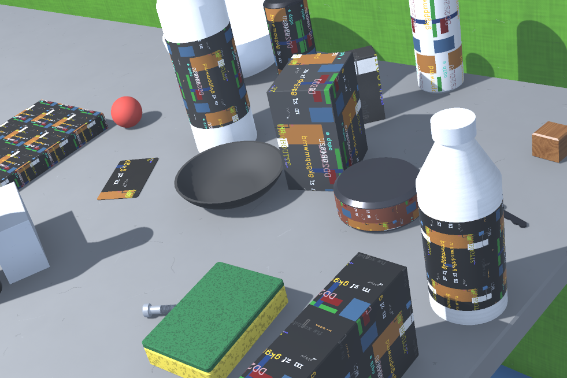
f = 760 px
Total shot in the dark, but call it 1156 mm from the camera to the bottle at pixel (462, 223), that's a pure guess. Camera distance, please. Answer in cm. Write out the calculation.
True span ≈ 5.8 cm
Edges: (420, 218), (503, 214)
Span in the image = √((503 − 420)² + (218 − 214)²) = 83 px
Depth = focal length × true span ÷ span in the image = 760 × 5.8 ÷ 83 = 53.1 cm
